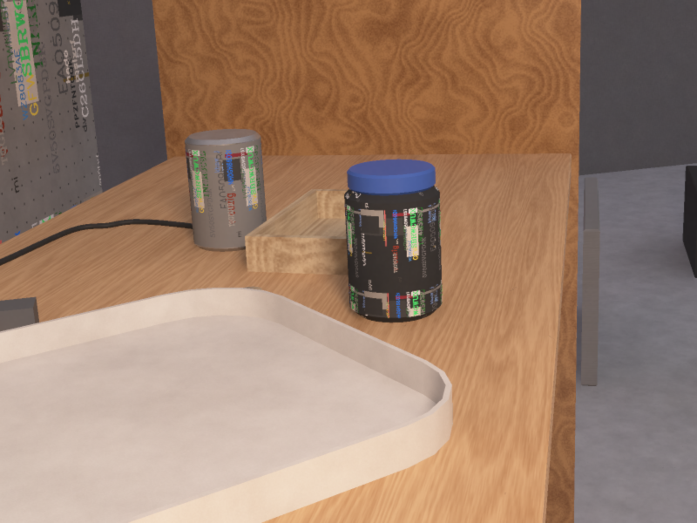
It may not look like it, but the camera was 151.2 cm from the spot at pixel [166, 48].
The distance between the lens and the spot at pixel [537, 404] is 64.4 cm.
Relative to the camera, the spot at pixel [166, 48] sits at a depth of 151.2 cm.
